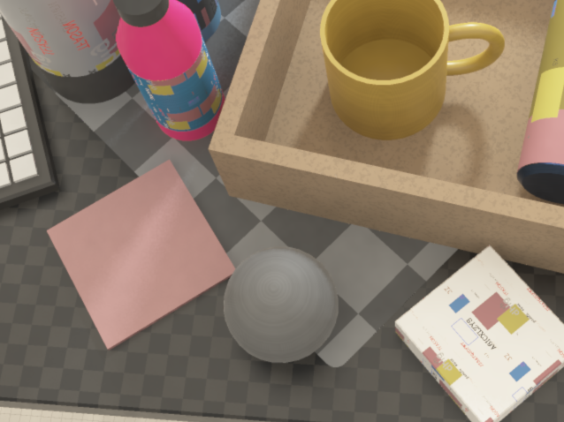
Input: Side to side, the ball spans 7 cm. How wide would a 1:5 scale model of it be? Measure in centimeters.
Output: 1.4
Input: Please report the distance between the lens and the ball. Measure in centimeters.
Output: 59.8
